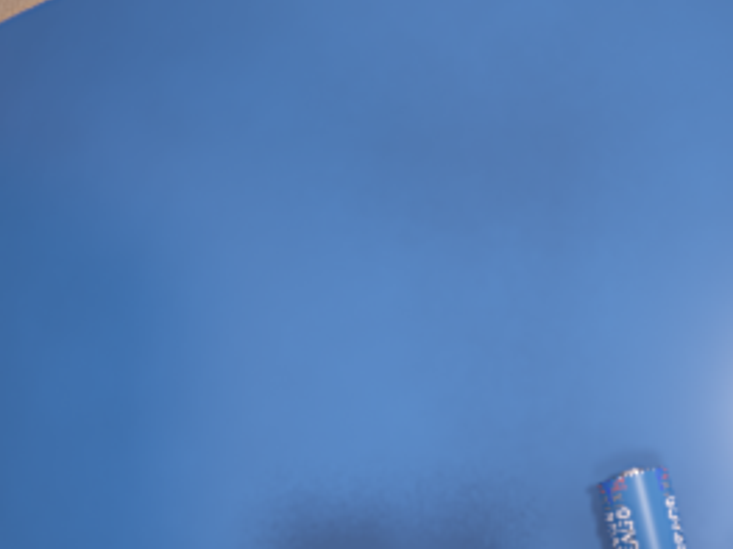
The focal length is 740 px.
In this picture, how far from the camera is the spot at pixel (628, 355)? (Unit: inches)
8.4 inches
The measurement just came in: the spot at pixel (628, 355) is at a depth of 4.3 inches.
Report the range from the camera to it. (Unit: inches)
4.3 inches
